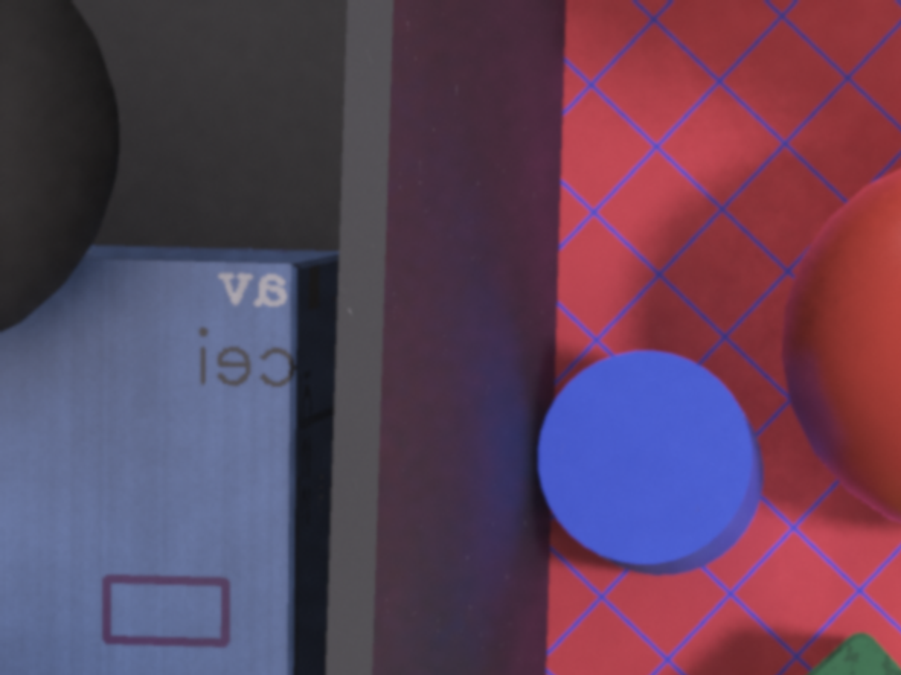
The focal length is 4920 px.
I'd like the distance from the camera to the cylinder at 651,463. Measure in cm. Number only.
80
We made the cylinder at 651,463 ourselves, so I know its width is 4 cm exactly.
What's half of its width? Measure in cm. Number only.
2
